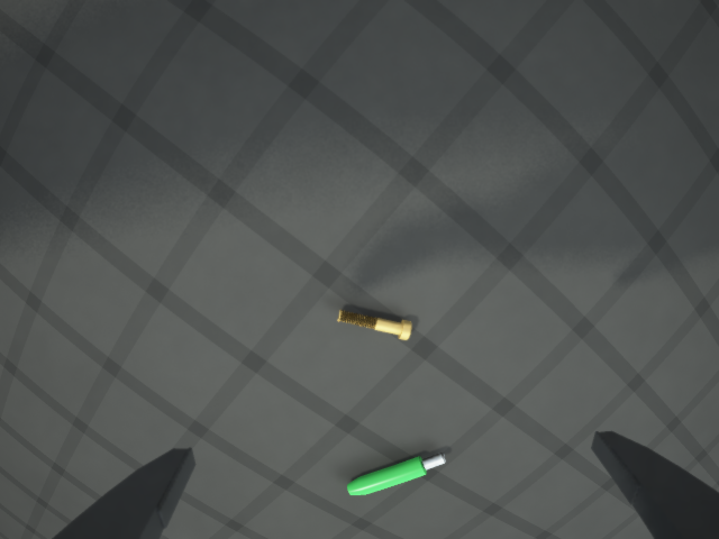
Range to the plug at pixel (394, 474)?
About 19.7 centimeters.
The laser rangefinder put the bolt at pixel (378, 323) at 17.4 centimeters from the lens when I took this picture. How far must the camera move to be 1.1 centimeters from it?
16.3 centimeters.
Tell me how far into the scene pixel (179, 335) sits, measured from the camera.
About 18.3 centimeters.
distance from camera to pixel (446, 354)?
About 18.5 centimeters.
